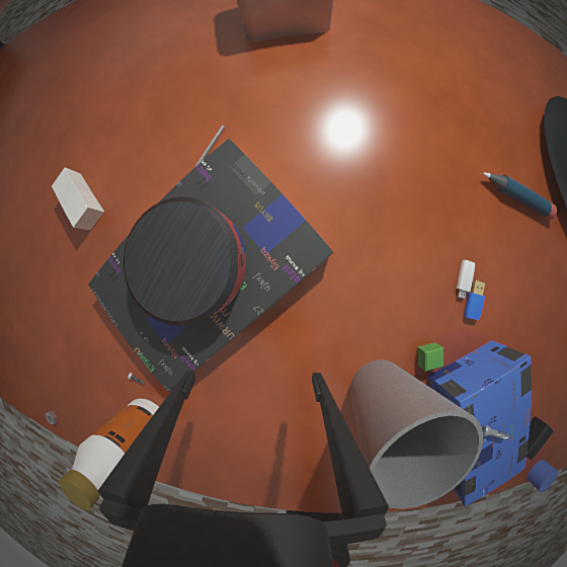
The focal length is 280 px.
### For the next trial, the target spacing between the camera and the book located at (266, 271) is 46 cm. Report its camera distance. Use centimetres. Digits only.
19.8

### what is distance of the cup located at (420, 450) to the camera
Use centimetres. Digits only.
15.5

